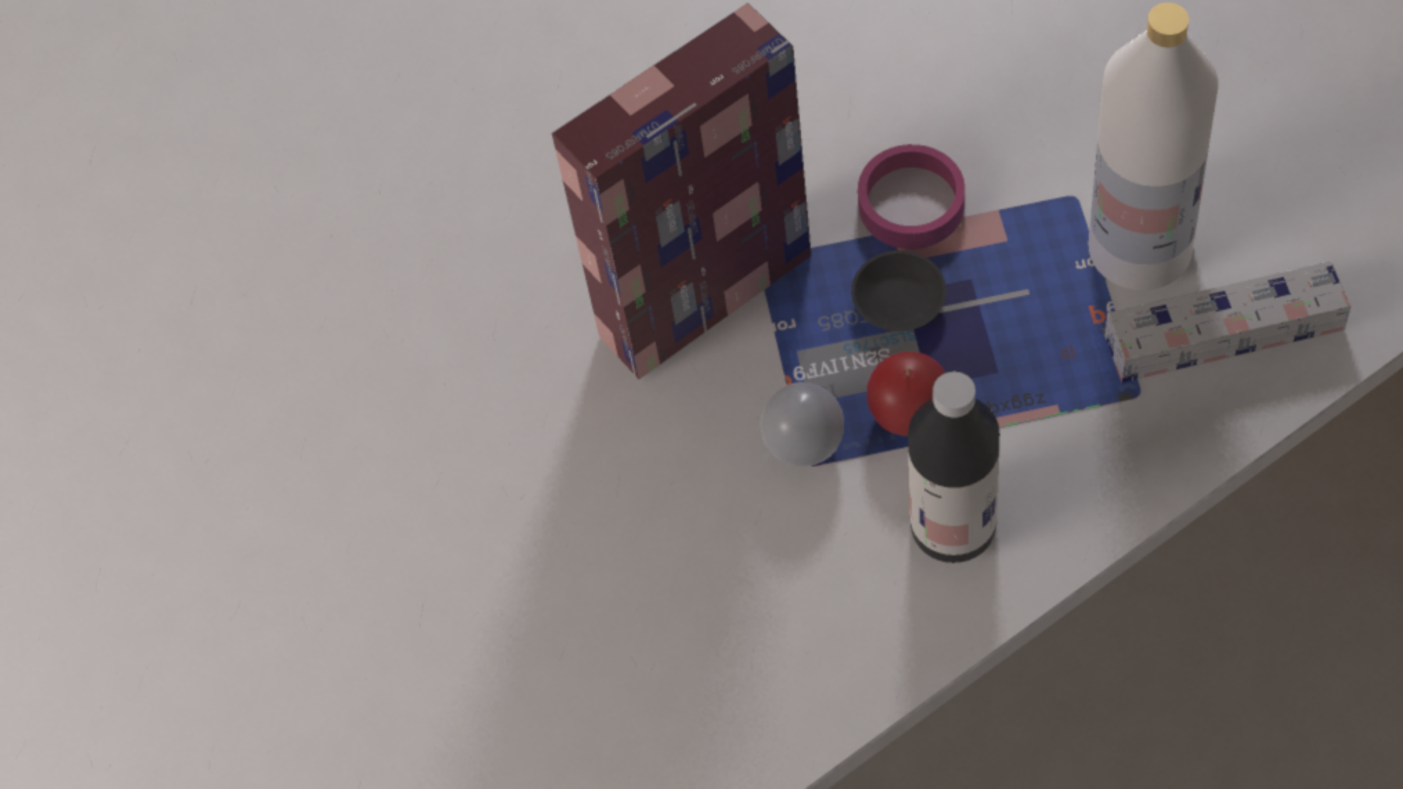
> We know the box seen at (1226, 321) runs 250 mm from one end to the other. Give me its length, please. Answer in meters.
0.25 meters
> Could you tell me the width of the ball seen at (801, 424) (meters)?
approximately 0.08 meters
